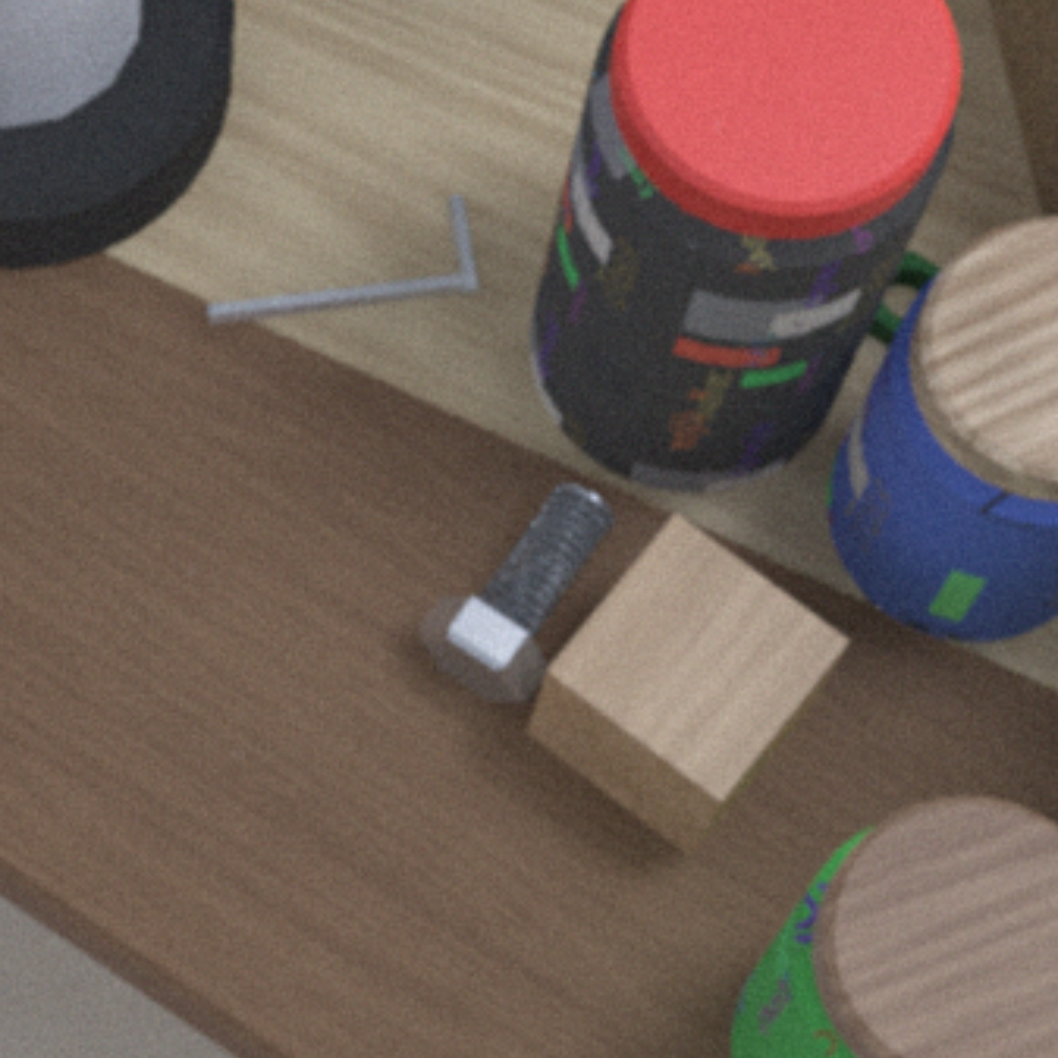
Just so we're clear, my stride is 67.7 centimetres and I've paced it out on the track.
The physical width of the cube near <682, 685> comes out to 4.7 centimetres.
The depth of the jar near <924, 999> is 69.9 centimetres.
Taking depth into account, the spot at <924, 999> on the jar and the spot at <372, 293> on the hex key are 23.2 centimetres apart.
